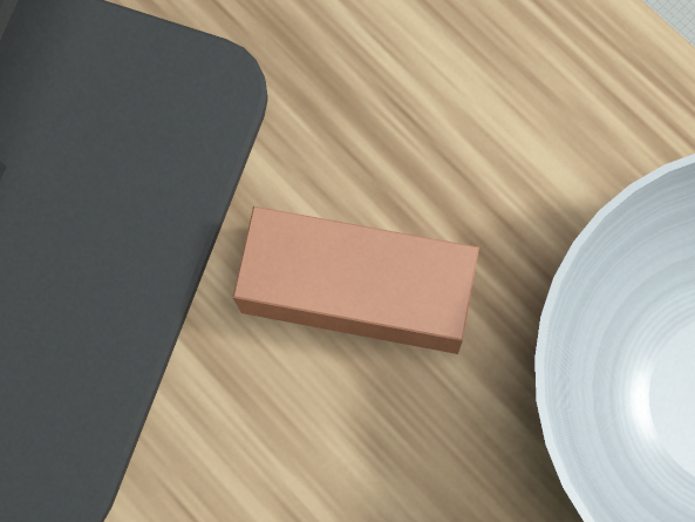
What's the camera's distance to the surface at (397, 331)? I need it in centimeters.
around 45.1 centimetres
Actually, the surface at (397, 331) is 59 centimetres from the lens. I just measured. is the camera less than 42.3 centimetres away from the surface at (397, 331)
no
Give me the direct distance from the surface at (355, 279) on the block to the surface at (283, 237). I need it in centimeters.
around 4.2 centimetres
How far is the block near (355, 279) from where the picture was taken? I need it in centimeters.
around 59 centimetres
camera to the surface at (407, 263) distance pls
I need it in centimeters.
around 59.1 centimetres
